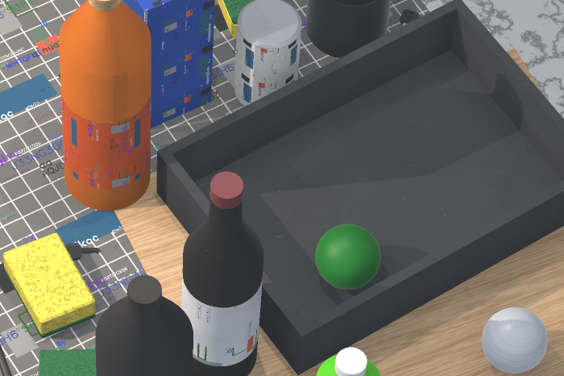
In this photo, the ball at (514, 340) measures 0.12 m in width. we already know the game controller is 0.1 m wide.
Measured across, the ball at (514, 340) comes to 0.12 m.
